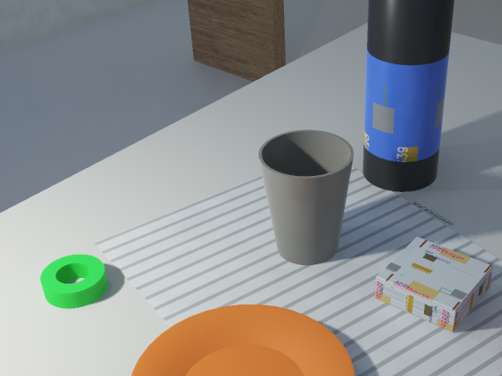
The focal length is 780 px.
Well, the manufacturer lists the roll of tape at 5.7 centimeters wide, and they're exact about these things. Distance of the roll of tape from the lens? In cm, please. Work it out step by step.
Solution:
Actual size = 5.7 cm, as given
Opposite edges: (43, 289), (105, 273)
Size in pixels = √((105 − 43)² + (289 − 273)²) = 64 px
Distance from the camera = focal length × actual size ÷ size in pixels = 780 × 5.7 ÷ 64 = 69.5 cm
